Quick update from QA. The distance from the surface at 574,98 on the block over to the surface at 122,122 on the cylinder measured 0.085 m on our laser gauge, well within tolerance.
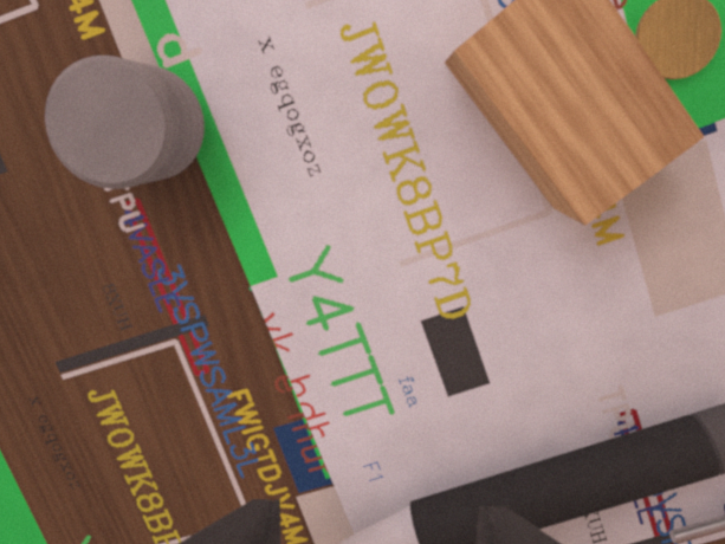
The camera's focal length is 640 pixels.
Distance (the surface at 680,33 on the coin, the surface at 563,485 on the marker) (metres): 0.103
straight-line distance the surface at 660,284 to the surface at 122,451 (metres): 0.141
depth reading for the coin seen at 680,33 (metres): 0.135
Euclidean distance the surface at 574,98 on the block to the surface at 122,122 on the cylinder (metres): 0.085
